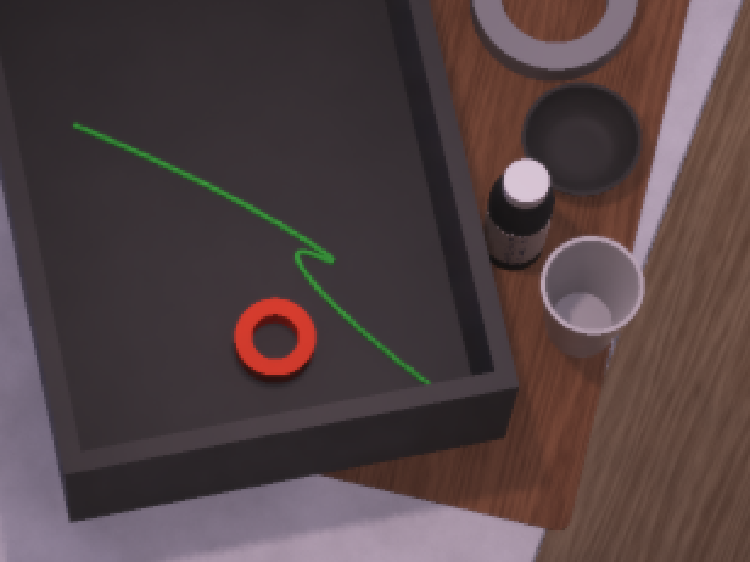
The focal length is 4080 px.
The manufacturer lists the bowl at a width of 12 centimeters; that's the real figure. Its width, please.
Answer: 12 centimeters
